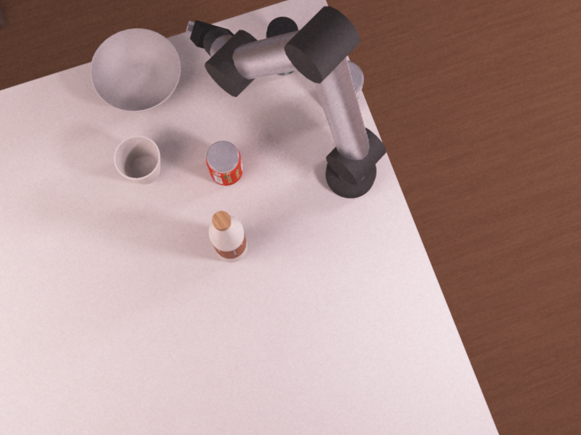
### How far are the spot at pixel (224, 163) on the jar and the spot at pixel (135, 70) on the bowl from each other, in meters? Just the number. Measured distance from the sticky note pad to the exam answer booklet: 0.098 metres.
0.308

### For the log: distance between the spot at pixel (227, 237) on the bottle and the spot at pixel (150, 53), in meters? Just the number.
0.475

